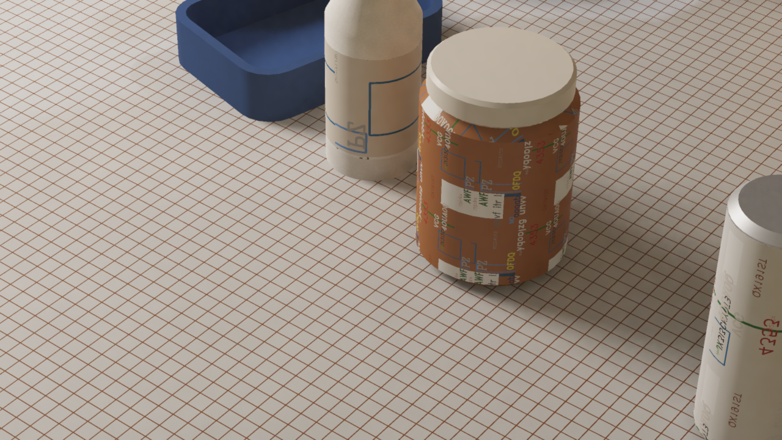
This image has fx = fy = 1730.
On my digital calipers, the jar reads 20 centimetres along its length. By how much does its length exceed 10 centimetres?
10 centimetres
